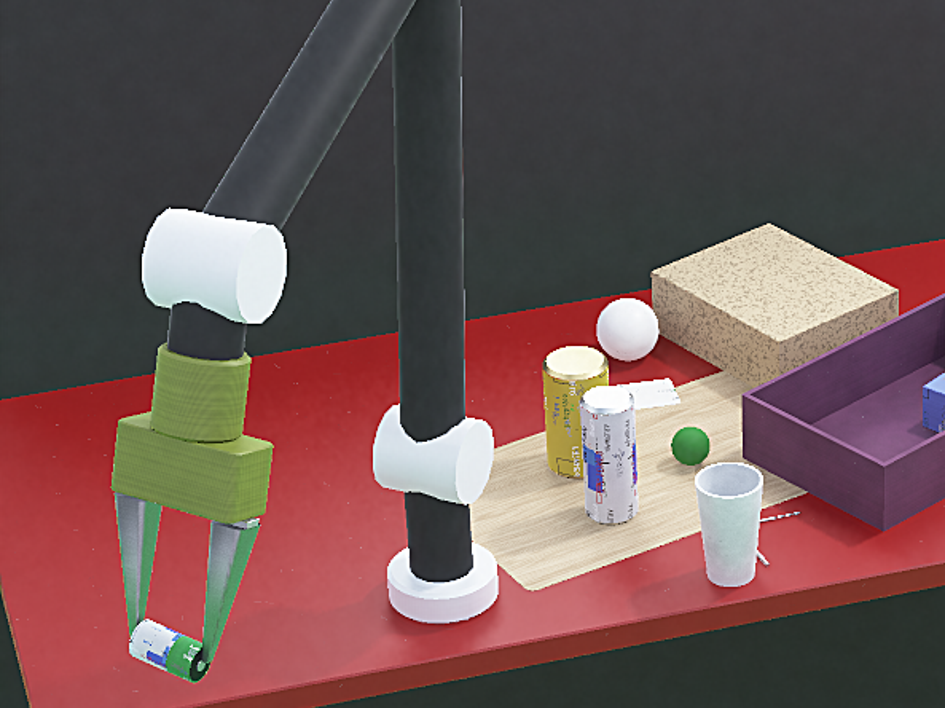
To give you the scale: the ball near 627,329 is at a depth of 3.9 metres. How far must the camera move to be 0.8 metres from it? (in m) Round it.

That would be 3.1 metres.

